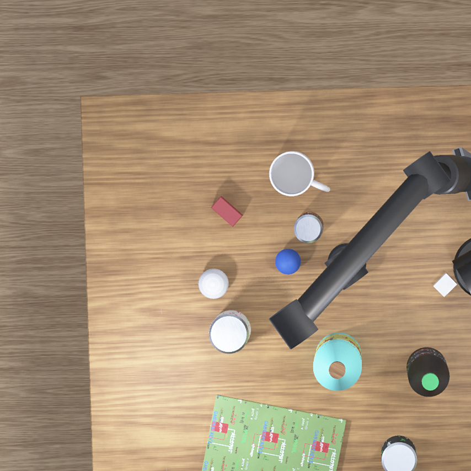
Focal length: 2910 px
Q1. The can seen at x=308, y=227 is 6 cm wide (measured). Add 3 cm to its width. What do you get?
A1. 9 cm

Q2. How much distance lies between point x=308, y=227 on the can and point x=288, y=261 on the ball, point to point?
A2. Around 13 cm

